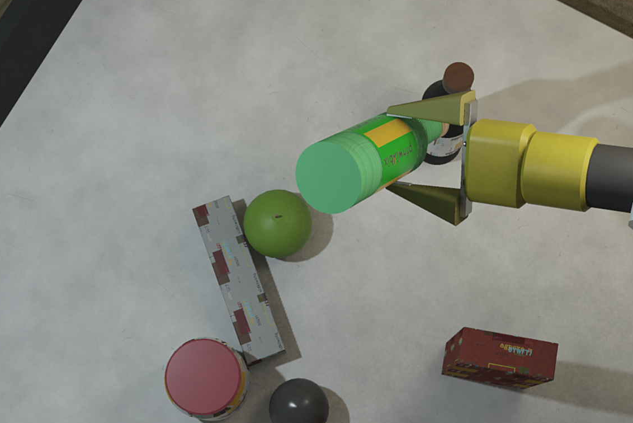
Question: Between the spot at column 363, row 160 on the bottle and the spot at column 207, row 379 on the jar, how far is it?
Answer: 36.9cm.

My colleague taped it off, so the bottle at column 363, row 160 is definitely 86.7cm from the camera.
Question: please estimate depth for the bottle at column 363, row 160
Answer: 86.7cm.

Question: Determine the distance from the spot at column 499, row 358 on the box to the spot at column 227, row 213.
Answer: 36.1cm.

